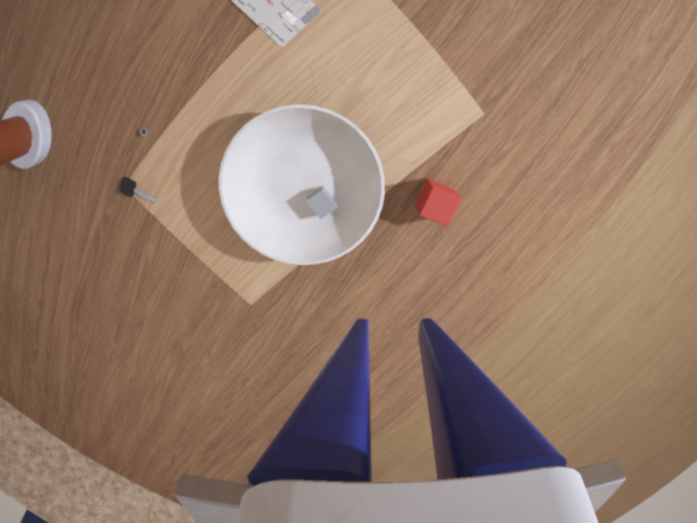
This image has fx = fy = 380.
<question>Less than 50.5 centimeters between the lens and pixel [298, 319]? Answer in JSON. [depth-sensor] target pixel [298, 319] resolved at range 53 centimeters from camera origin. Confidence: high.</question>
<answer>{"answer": false}</answer>
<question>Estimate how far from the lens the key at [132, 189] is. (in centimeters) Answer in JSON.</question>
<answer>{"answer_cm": 43.7}</answer>
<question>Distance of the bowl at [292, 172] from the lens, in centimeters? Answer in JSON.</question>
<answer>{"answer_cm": 42.9}</answer>
